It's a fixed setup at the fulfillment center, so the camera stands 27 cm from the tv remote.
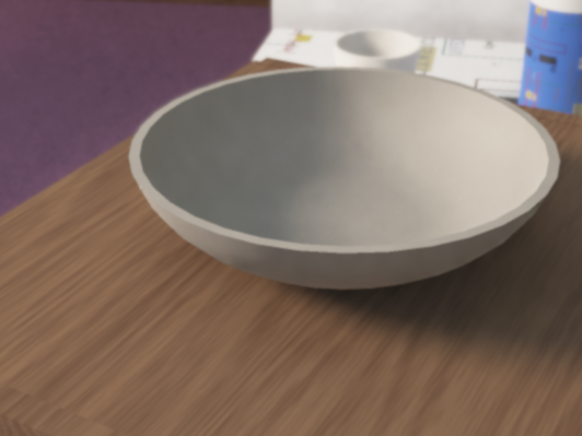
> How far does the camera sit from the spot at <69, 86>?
The depth of the spot at <69, 86> is 327.8 cm.
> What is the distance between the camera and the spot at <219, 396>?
The distance between the lens and the spot at <219, 396> is 23.5 cm.
